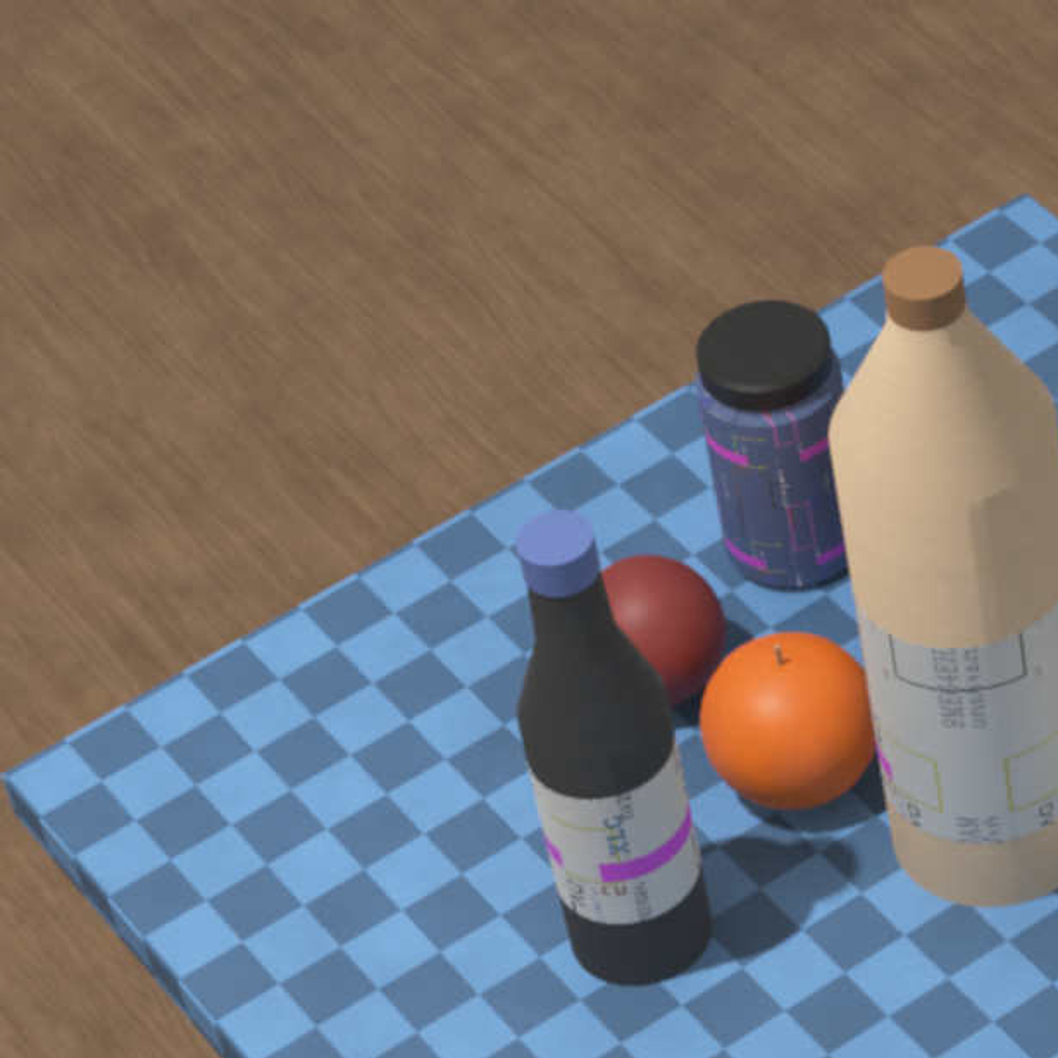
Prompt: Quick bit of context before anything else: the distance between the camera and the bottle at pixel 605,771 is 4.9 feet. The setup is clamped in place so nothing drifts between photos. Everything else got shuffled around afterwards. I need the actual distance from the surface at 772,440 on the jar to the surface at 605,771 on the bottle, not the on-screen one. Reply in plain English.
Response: I get 0.6 feet.

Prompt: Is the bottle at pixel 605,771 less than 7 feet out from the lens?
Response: Yes

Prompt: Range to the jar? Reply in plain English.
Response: The depth is 5.4 feet.

